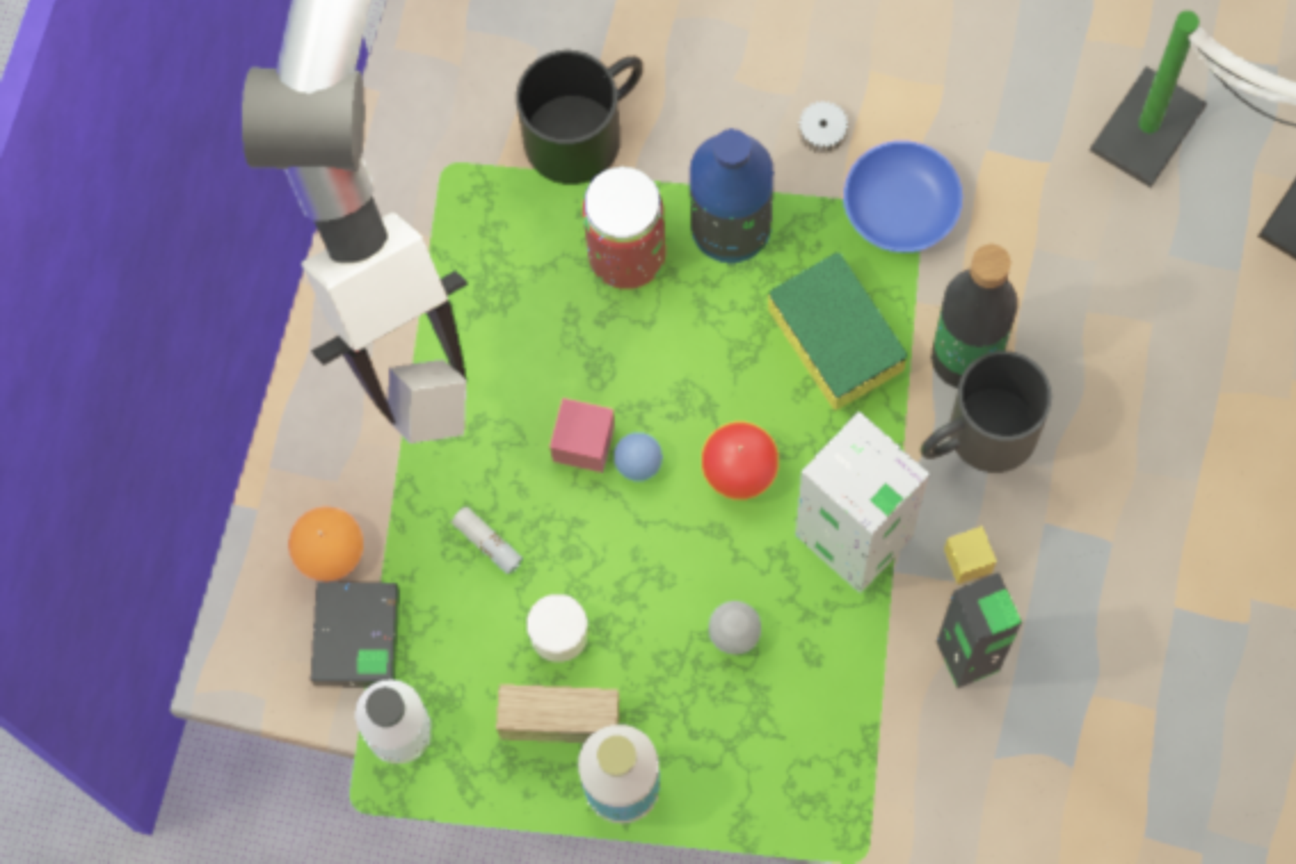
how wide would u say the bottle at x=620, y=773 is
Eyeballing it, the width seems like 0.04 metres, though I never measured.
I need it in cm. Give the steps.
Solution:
Distance from the camera ≈ 214.3 cm
Opposite edges: (581, 773), (657, 773)
Size in pixels = 657 - 581 = 76 px
Focal length ≈ 2800 px
True size = distance from the camera × size in pixels / focal length = 214.3 × 76 / 2800 = 5.8 cm
